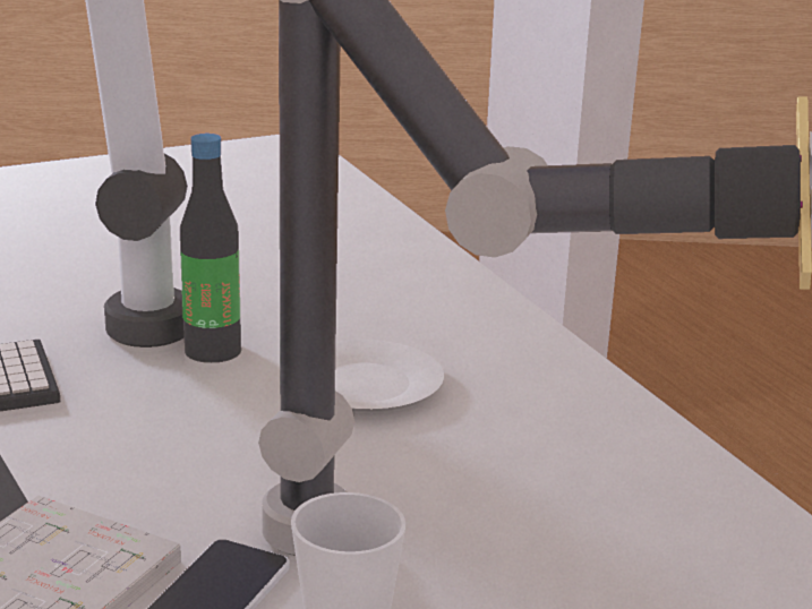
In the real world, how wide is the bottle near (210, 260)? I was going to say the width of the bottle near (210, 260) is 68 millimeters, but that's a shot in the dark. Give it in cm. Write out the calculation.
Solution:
Depth: about 141.2 cm
Endpoints: (181, 249), (238, 247)
Apparent size = sqrt((238 - 181)^2 + (249 - 247)^2) = 57 px
Focal length: about 1410 px
Actual size = depth * apparent size / focal length = 141.2 * 57 / 1410 = 5.7 cm
